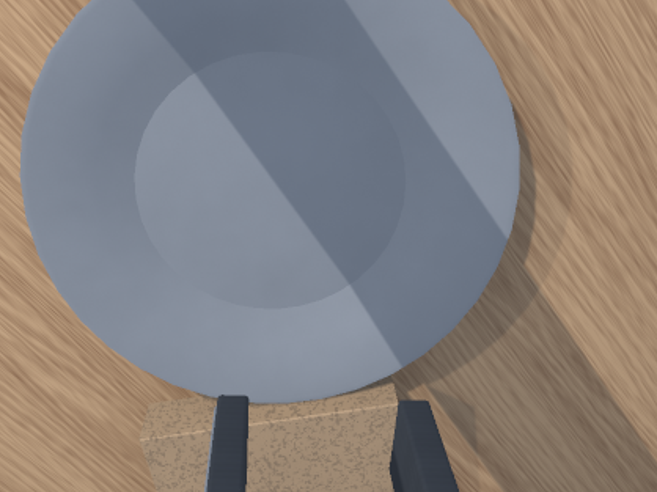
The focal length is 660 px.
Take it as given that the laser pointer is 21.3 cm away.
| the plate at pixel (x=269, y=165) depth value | 31.5 cm |
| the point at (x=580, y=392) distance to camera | 38.7 cm |
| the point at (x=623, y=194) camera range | 33.8 cm |
